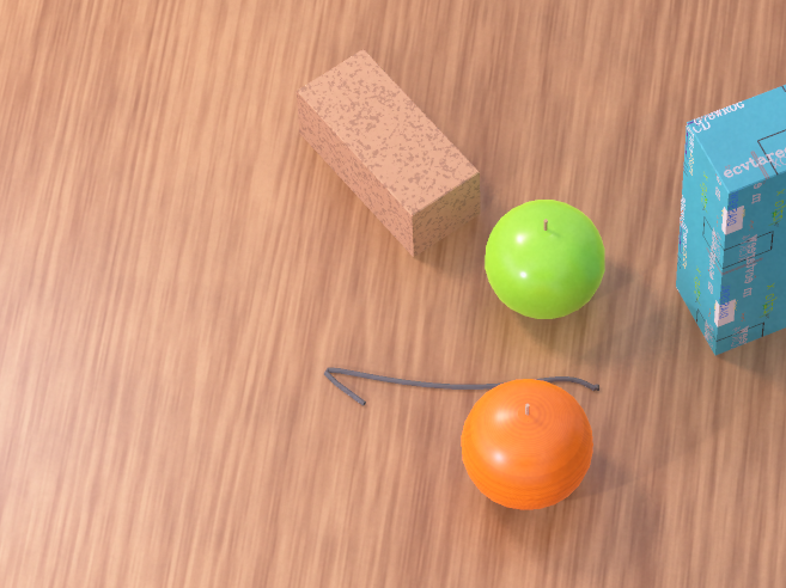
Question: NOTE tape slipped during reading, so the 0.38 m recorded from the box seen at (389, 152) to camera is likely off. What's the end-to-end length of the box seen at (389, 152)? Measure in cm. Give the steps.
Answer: Distance ≈ 273.3 cm
Endpoints: (320, 77), (458, 227)
Apparent size = √((458 - 320)² + (227 - 77)²) = 204 px
Focal length ≈ 4100 px
True size = distance × apparent size / focal length = 273.3 × 204 / 4100 = 13.6 cm
